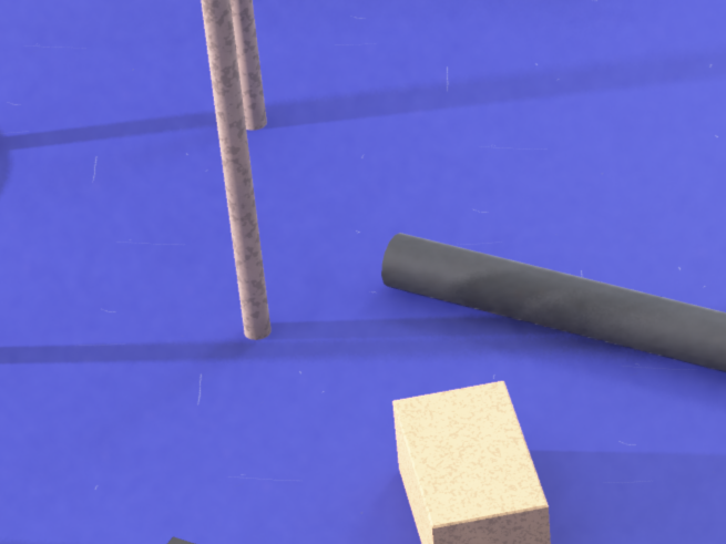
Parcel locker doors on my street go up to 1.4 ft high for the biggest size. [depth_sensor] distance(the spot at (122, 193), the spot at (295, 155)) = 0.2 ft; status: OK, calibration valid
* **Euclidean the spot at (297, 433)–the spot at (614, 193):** 0.5 ft
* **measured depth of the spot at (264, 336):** 3.4 ft
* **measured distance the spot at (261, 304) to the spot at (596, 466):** 0.4 ft
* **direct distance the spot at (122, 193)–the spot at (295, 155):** 0.2 ft
